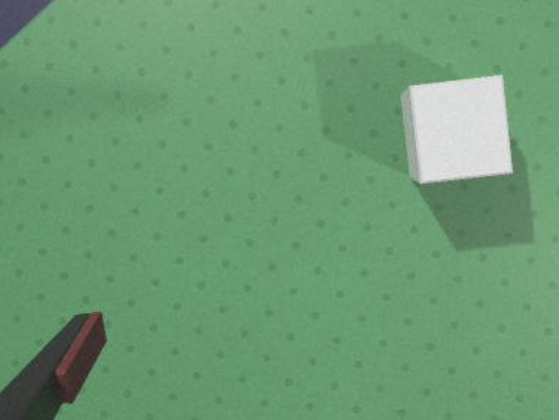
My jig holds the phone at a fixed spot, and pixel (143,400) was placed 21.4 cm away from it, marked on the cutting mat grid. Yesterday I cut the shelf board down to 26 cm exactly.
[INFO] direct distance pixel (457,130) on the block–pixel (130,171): 10.6 cm
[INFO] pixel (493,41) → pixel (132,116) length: 11.8 cm
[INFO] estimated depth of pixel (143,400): 21.4 cm
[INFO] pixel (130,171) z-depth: 20.6 cm
